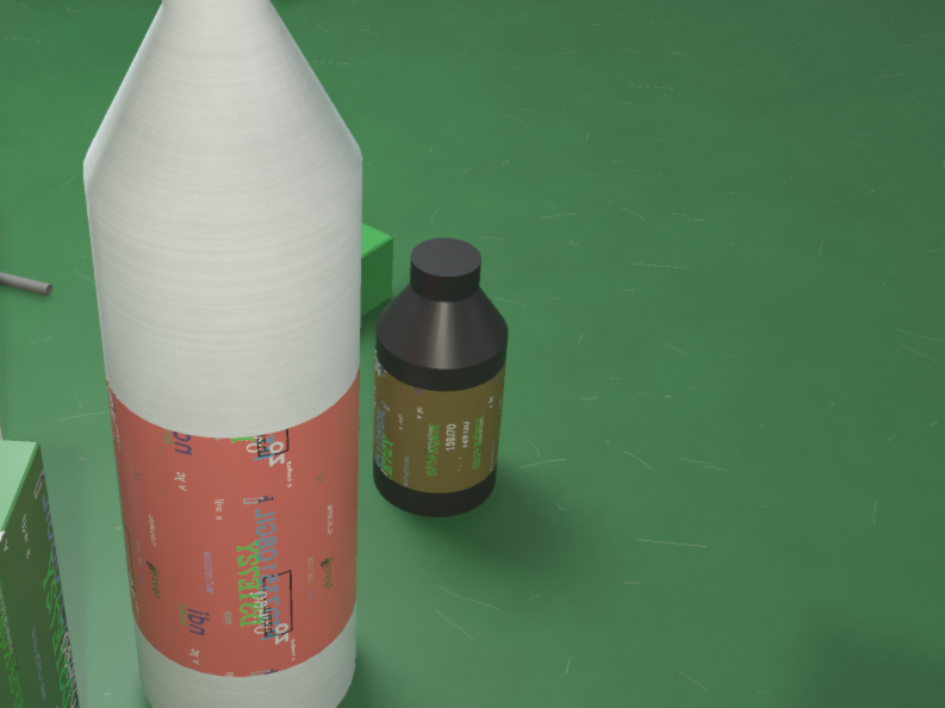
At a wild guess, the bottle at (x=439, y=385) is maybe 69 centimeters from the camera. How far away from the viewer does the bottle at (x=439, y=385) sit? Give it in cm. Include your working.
Real size ≈ 5.6 cm
Edge pixels: (375, 372), (503, 382)
Size in the image = √((503 − 375)² + (382 − 372)²) = 128 px
Focal length ≈ 1480 px
Distance from the camera = focal length × real size / size in the image = 1480 × 5.6 / 128 = 64.8 cm
